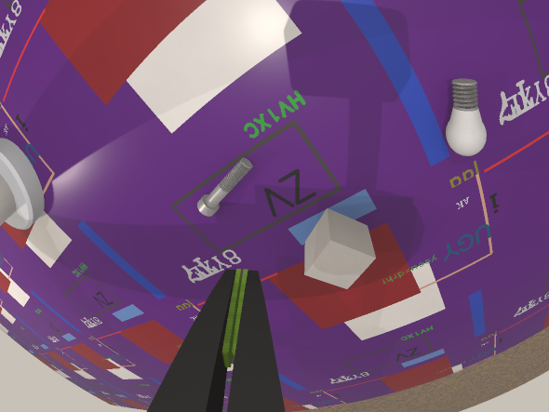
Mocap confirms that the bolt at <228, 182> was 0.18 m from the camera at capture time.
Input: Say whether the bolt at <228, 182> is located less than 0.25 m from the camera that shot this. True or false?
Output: true
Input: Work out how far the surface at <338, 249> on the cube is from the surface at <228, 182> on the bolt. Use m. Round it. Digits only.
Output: 0.08
